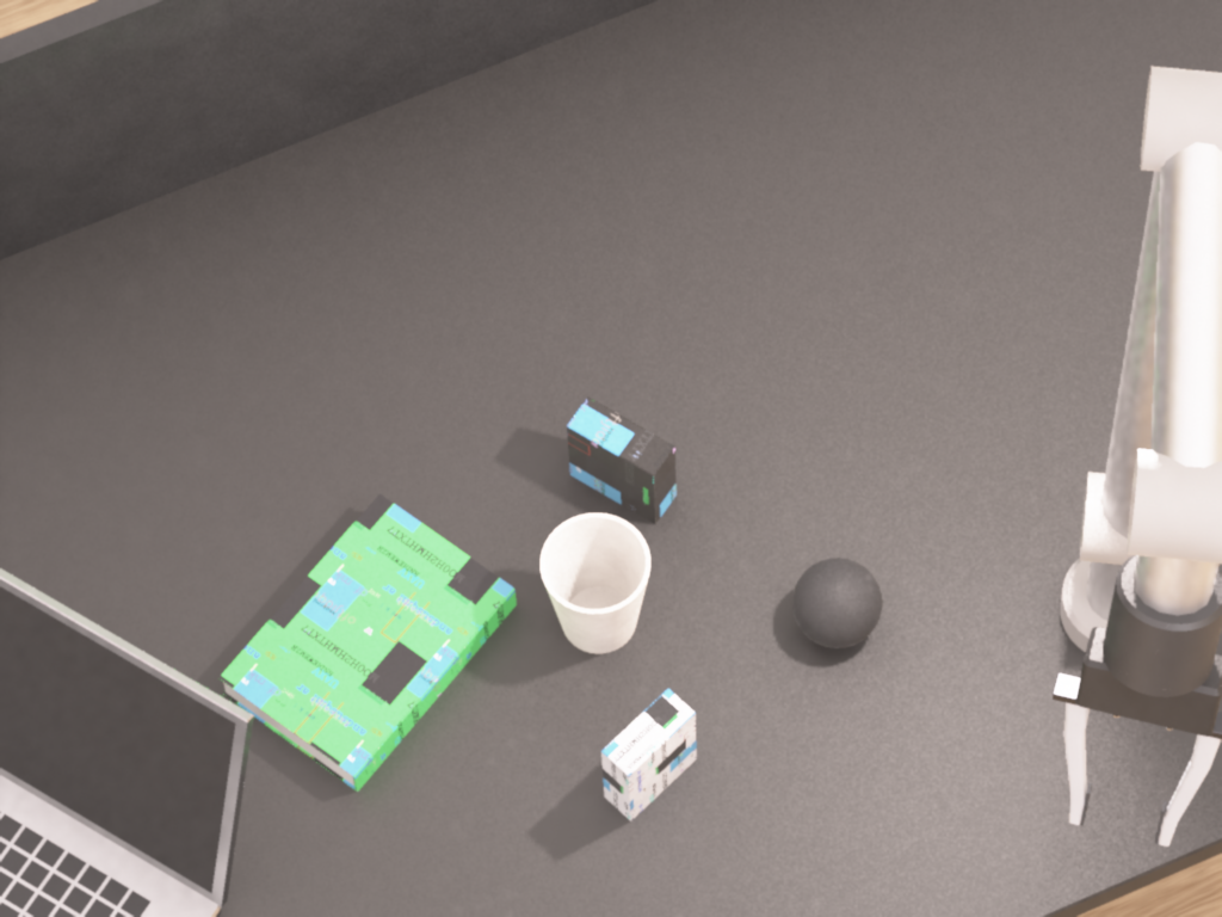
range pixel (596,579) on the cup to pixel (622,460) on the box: 0.1 m.
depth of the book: 3.41 m.
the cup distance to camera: 3.45 m.
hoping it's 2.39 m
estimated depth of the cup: 3.45 m.
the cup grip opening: 0.08 m.
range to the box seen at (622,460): 3.41 m.
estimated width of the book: 0.13 m.
